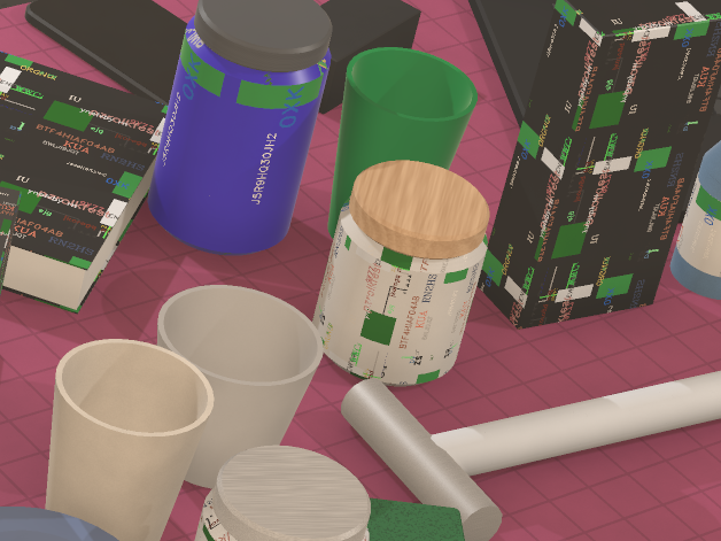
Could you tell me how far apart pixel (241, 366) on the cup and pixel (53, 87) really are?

0.27 m

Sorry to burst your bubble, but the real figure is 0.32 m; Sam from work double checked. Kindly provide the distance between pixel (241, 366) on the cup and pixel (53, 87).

0.32 m

